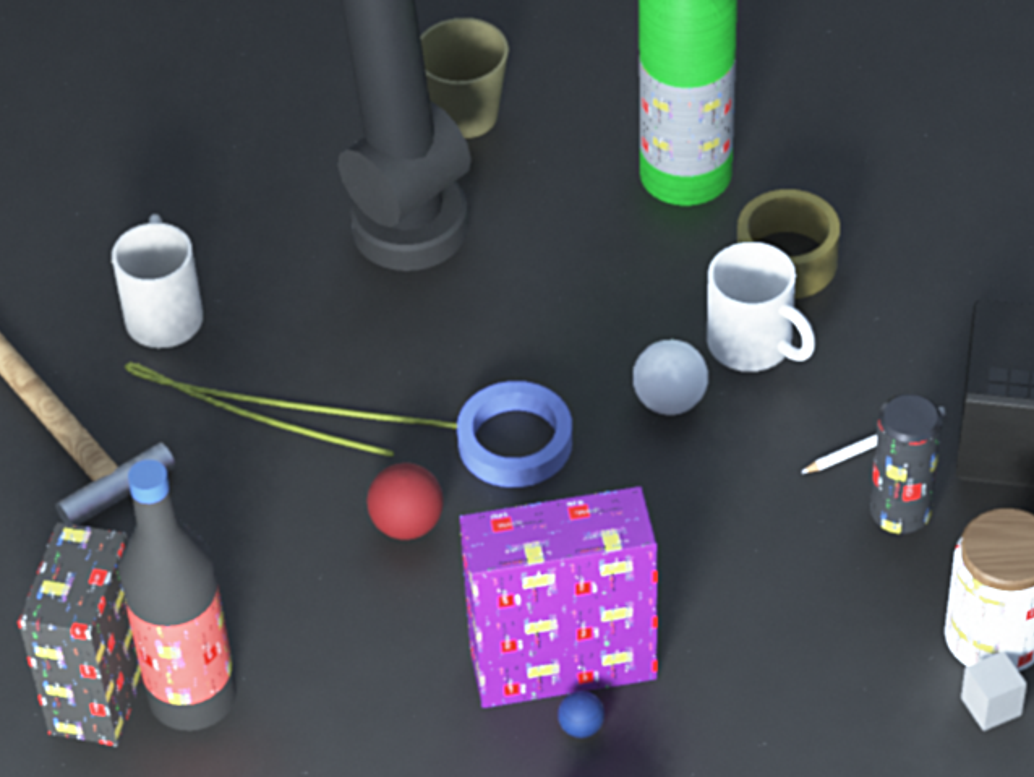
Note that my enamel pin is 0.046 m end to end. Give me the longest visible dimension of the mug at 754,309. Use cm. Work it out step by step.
Depth ≈ 282.9 cm
Edge pixels: (738, 246), (767, 367)
Size in pixels = √((767 - 738)² + (367 - 246)²) = 124 px
Focal length ≈ 3120 px
Physical size = depth · size in pixels / focal length = 282.9 · 124 / 3120 = 11.2 cm
